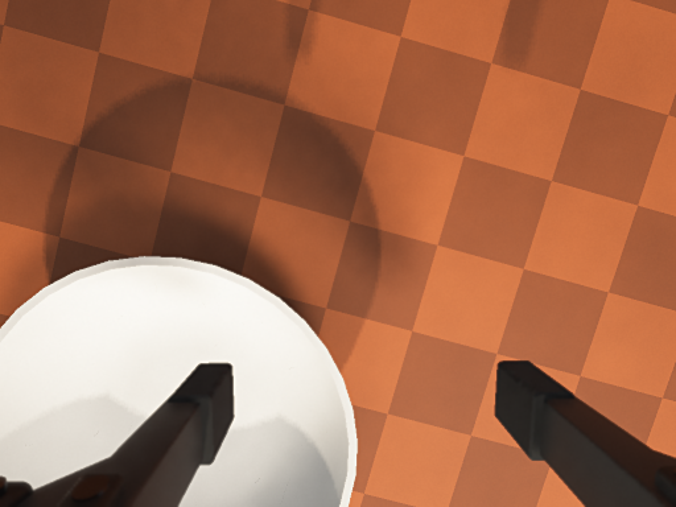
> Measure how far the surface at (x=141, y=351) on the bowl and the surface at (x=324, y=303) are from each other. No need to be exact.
3 in
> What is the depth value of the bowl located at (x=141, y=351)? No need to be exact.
6 in
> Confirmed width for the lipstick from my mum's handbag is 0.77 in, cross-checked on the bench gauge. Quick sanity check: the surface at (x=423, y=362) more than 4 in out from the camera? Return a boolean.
true
